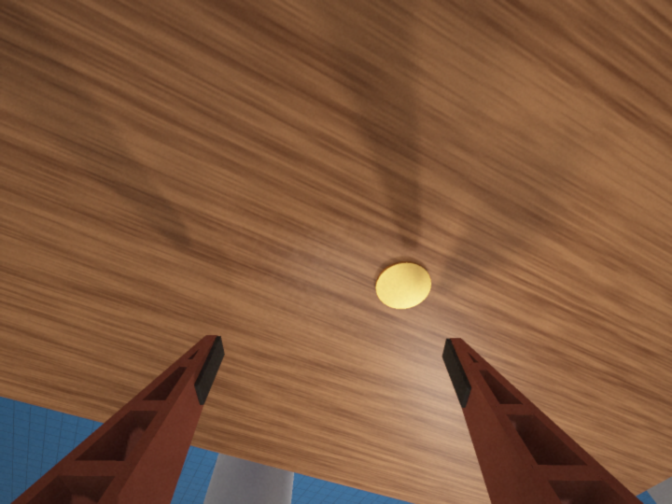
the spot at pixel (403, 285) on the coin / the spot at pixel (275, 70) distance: 10 centimeters
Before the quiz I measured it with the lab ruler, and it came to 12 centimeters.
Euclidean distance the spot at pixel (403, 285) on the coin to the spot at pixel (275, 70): 12 centimeters
